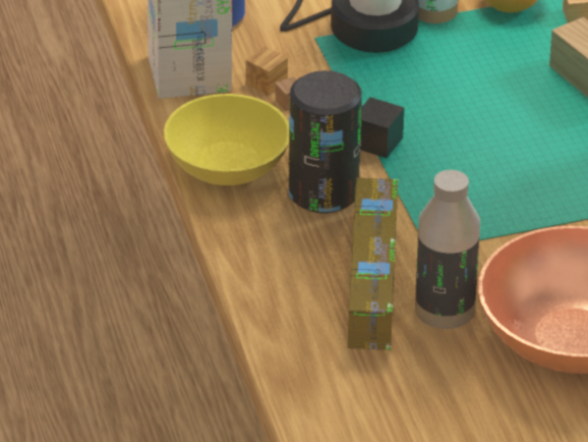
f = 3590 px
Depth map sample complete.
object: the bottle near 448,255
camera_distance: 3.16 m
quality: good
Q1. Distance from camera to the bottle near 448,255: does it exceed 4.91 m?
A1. No

